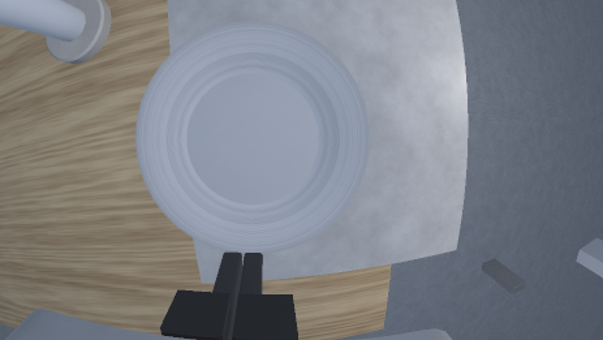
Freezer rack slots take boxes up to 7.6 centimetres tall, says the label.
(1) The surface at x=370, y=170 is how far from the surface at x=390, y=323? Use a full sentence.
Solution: The direct distance between the surface at x=390, y=323 and the surface at x=370, y=170 works out to 132.2 centimetres.
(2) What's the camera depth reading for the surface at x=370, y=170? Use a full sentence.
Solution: The surface at x=370, y=170 has a depth from the camera of 33.1 centimetres.
